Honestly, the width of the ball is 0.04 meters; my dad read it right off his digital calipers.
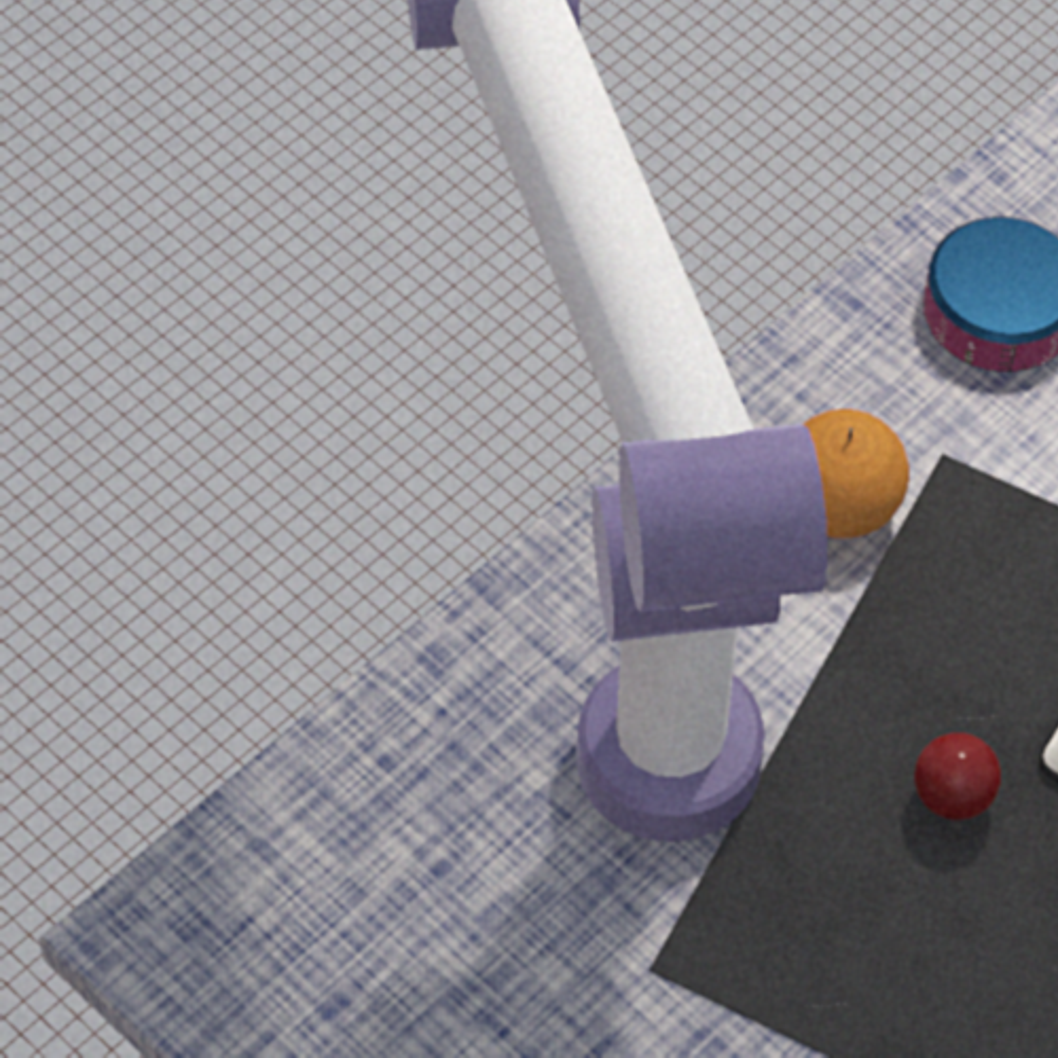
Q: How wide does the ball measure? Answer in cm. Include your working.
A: Physical size = 4.0 cm (as stated)
Answer: 4.0 cm
